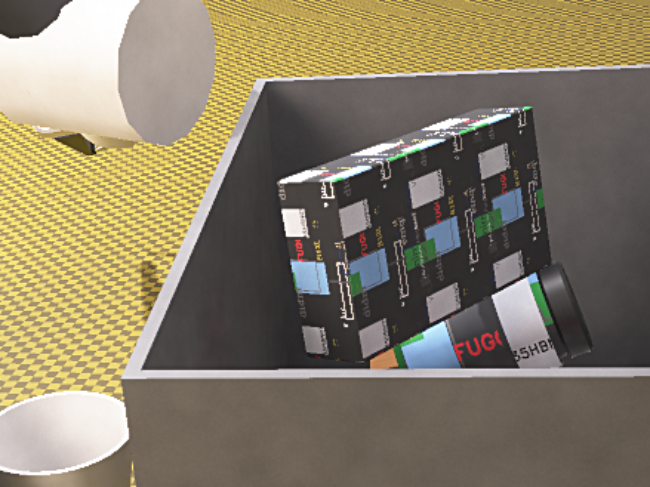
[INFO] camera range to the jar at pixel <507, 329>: 78 centimeters.
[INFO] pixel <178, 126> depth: 89 centimeters.
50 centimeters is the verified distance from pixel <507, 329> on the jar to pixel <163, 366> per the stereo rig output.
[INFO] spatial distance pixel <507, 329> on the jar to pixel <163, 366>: 50 centimeters.
